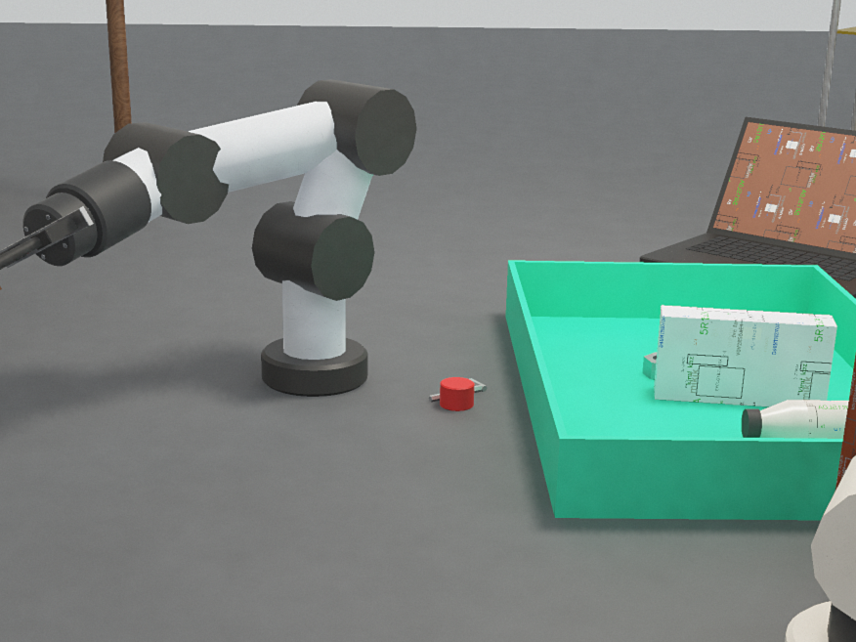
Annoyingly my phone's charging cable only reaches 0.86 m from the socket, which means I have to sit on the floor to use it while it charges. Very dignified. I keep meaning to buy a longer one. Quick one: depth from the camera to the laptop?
~2.04 m.
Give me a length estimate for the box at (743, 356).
~0.18 m.
